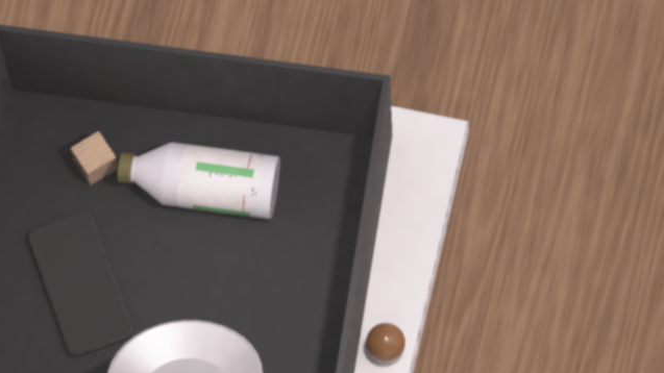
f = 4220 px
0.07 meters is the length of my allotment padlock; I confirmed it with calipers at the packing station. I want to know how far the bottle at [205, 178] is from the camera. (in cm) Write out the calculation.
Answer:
Actual span ~ 16.3 cm
Edges: (119, 167), (276, 188)
Span in the image = sqrt((276 - 119)**2 + (188 - 167)**2) = 158 px
Depth = focal length * actual span / span in the image = 4220 * 16.3 / 158 = 435.4 cm
